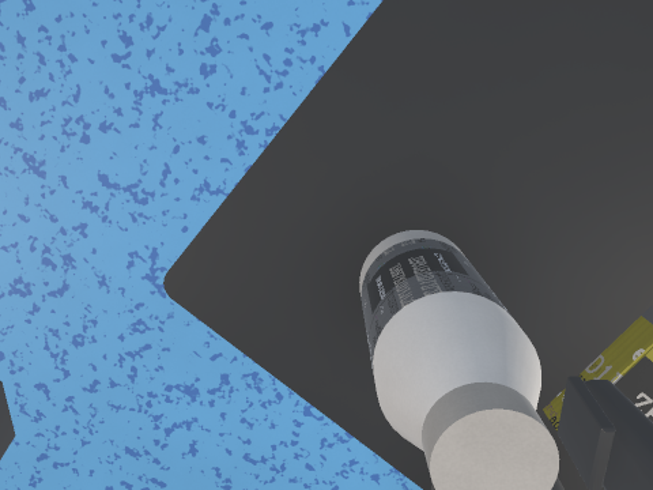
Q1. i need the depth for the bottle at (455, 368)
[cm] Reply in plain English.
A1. Roughly 16.6 centimetres from the viewpoint.

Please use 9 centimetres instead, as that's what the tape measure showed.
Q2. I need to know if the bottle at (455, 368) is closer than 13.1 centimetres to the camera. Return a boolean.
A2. true

